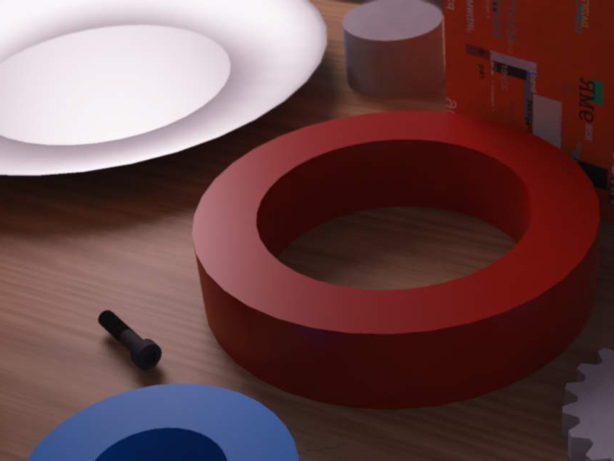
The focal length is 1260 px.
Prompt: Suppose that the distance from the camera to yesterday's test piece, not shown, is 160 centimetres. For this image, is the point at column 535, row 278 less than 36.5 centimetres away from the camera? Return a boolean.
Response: true

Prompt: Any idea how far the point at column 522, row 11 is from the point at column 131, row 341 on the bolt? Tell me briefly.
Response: ~14.4 centimetres

